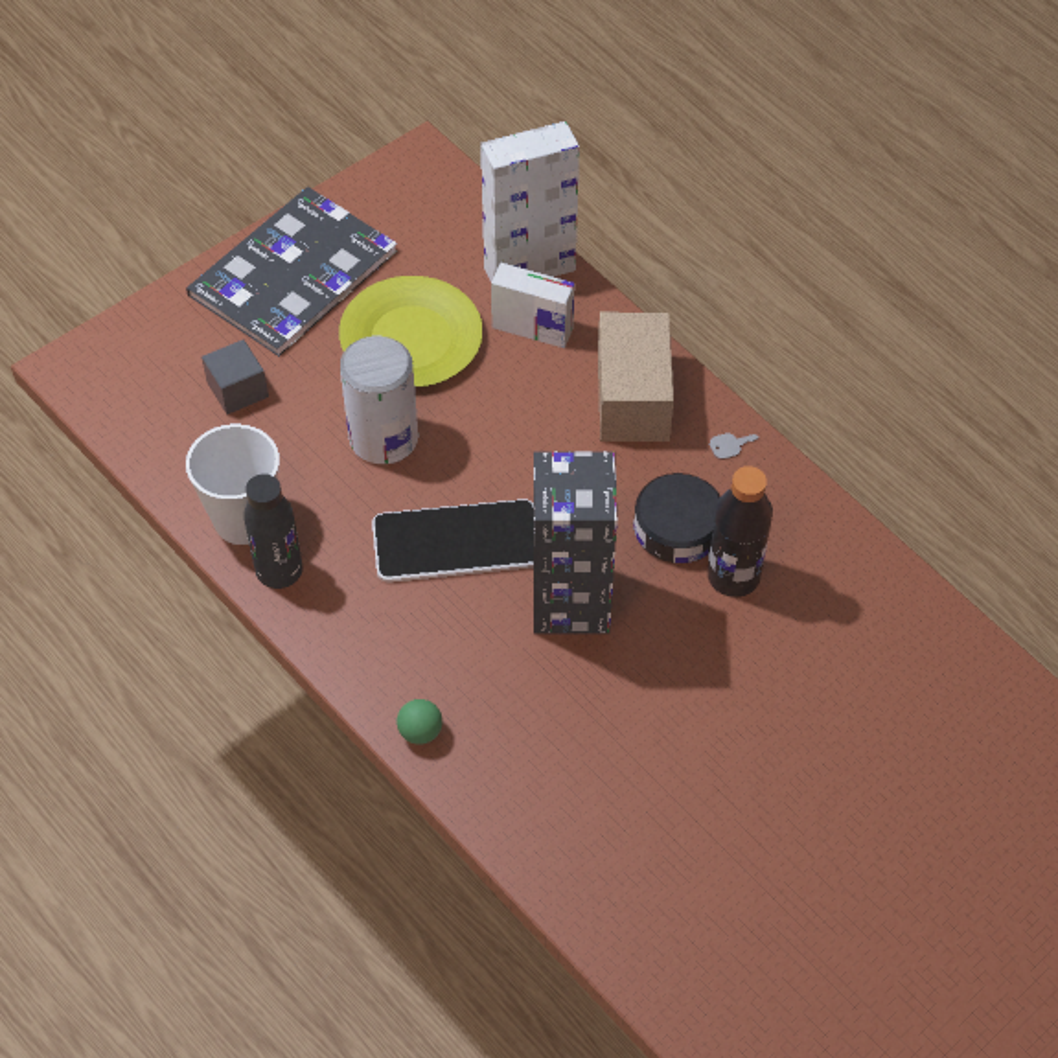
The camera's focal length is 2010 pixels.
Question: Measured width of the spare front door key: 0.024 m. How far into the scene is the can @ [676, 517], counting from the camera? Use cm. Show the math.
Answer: True span ≈ 7.3 cm
Edge pixels: (636, 510), (712, 524)
Span in the image = √((712 - 636)² + (524 - 510)²) = 77 px
Distance from the camera = focal length × true span / span in the image = 2010 × 7.3 / 77 = 190.6 cm
